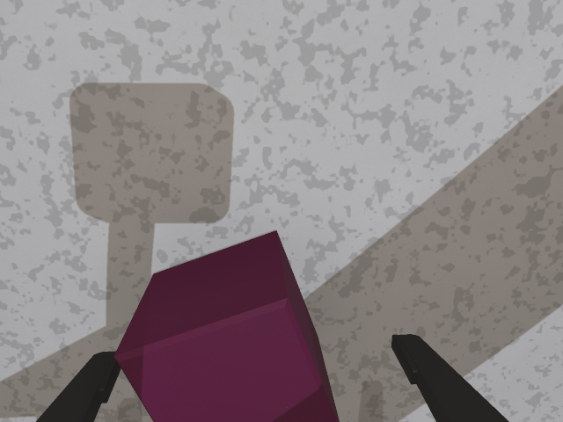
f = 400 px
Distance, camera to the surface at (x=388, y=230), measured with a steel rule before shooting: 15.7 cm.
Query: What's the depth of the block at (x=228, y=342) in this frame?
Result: 10.8 cm.
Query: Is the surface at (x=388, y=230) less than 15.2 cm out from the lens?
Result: No.
